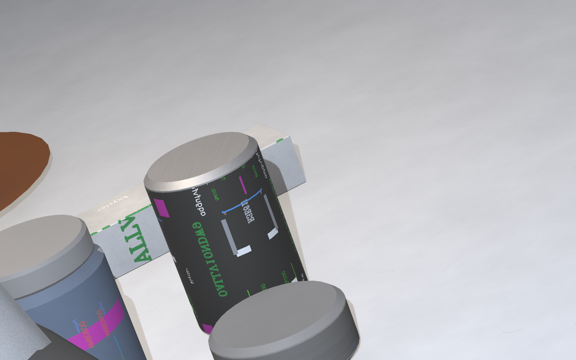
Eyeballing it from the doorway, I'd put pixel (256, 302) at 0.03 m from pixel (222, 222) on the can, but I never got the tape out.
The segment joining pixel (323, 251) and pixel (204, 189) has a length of 0.15 m.
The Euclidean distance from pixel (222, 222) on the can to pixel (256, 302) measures 0.05 m.
